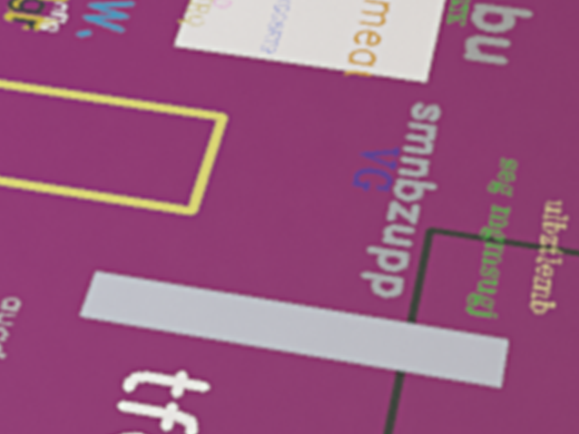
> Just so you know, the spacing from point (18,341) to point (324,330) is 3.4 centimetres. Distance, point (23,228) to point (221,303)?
2.6 centimetres
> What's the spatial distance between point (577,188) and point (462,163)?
1.4 centimetres
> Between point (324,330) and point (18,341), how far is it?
3.4 centimetres
